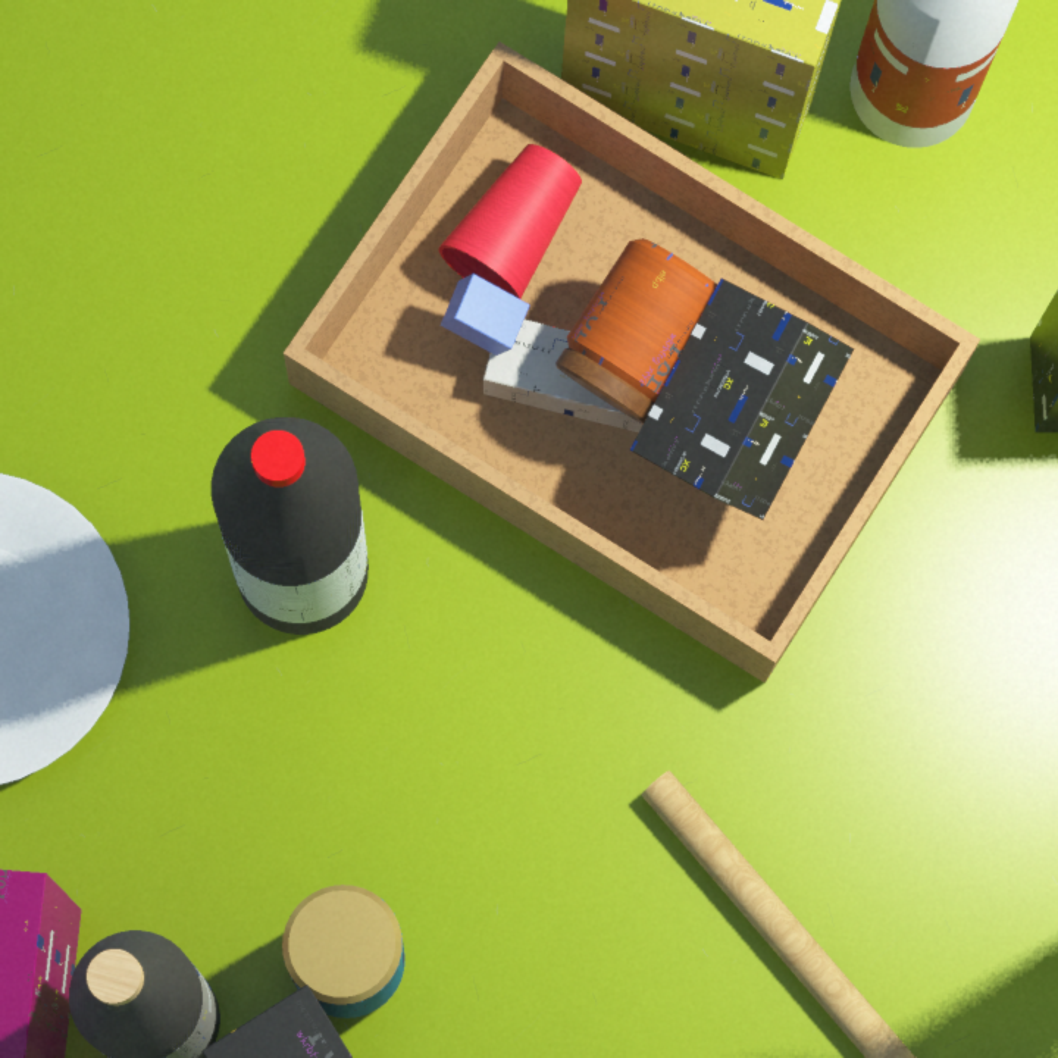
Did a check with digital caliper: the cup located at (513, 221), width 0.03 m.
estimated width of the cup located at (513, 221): 0.03 m.
